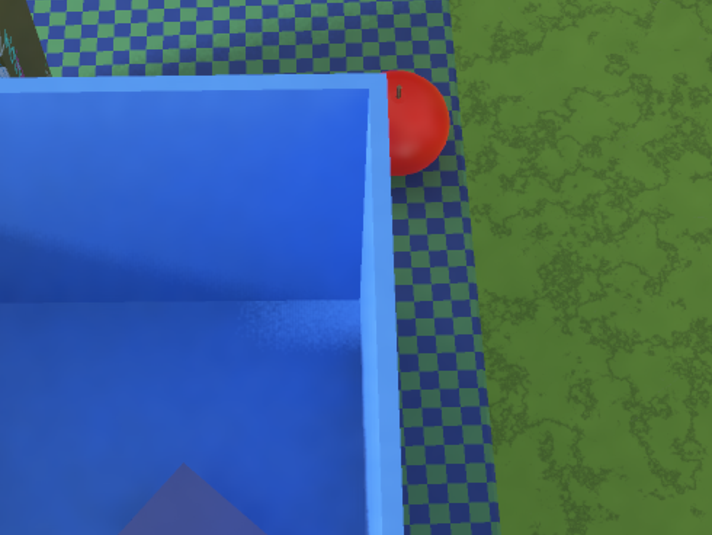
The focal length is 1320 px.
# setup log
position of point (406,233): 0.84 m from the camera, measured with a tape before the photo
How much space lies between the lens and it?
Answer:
0.84 m
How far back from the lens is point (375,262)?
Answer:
0.562 m
